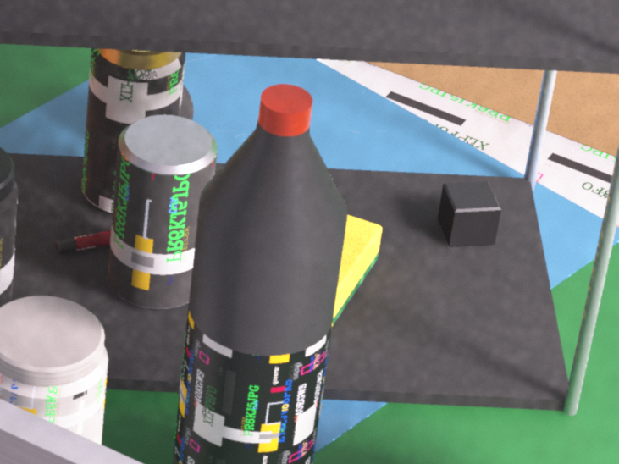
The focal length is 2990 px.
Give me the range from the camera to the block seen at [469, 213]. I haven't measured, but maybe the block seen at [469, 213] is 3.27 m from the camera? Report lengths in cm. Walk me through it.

True size ≈ 4.5 cm
Edges: (438, 215), (500, 212)
Apparent size = sqrt((500 - 438)^2 + (215 - 212)^2) = 62 px
Distance from the camera = focal length * true size / apparent size = 2990 * 4.5 / 62 = 217.0 cm
